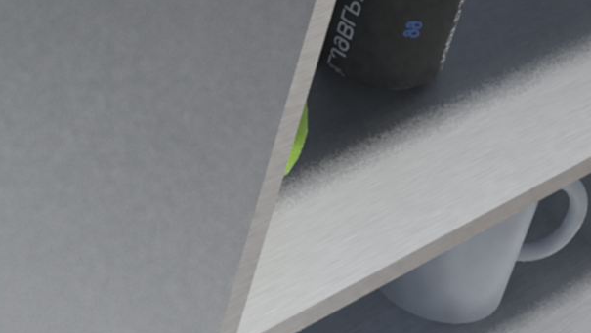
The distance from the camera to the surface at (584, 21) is 1176 millimeters.
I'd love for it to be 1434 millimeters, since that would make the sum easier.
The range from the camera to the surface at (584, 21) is 1176 millimeters.
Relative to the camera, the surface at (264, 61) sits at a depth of 818 millimeters.
